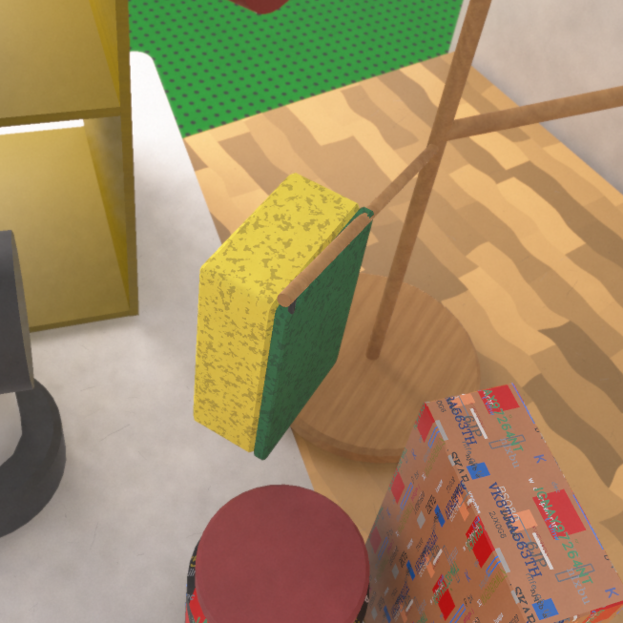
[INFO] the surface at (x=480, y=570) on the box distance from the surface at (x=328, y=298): 11.7cm
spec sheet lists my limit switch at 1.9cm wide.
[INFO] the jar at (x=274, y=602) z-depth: 35.6cm
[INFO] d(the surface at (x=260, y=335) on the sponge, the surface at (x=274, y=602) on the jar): 11.3cm
